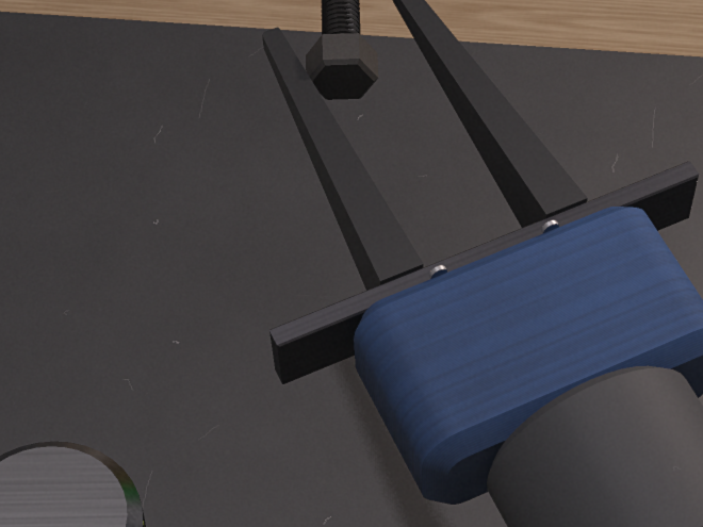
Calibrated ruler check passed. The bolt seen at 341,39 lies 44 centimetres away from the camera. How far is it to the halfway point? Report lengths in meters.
0.22 metres
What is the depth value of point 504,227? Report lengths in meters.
0.6 metres
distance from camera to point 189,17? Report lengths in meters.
1.377 metres
